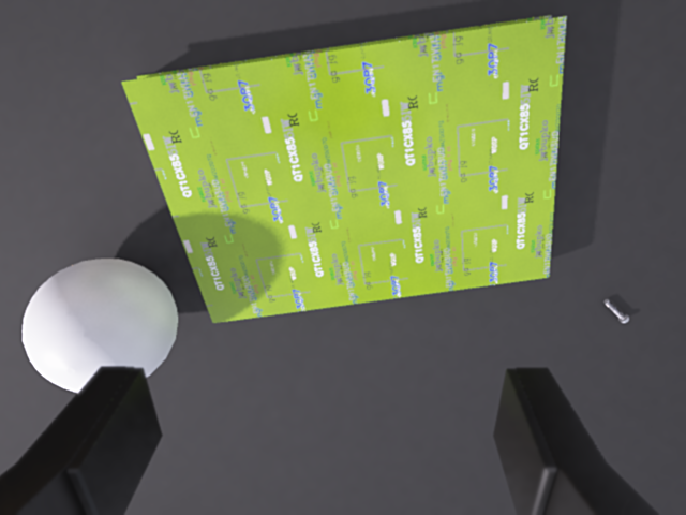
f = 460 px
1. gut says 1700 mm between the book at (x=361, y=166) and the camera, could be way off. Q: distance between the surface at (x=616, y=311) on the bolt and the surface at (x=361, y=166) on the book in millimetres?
184
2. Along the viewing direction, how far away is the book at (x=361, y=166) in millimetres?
215
